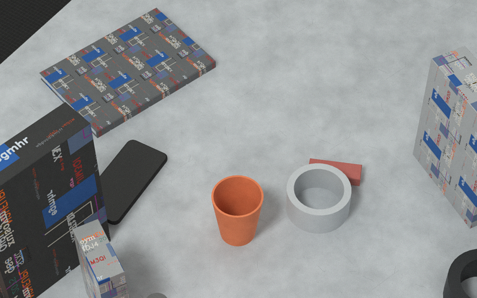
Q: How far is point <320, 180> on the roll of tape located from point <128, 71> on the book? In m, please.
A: 0.39
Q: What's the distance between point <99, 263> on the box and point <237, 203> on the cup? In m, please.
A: 0.29
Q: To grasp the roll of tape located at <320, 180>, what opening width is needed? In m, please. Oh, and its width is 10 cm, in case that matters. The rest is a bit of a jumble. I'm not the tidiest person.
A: 0.1
